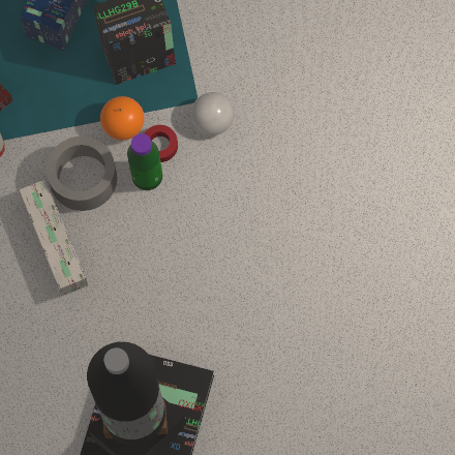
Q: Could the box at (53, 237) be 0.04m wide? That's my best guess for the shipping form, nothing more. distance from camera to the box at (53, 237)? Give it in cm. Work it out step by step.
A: Physical size ~ 4.2 cm
Endpoints: (41, 242), (67, 232)
Size in pixels = sqrt((67 - 41)**2 + (242 - 232)**2) = 28 px
Focal length ~ 1720 px
Distance = focal length * physical size / size in pixels = 1720 * 4.2 / 28 = 258.0 cm
